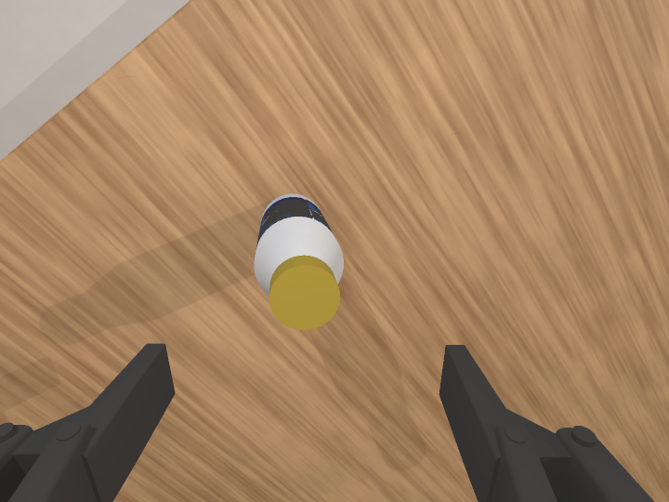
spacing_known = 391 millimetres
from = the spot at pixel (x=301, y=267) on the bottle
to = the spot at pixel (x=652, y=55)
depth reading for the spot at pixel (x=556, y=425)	460 millimetres
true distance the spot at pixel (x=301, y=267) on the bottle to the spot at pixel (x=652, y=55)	391 millimetres
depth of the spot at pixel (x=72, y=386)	350 millimetres
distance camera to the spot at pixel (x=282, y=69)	295 millimetres
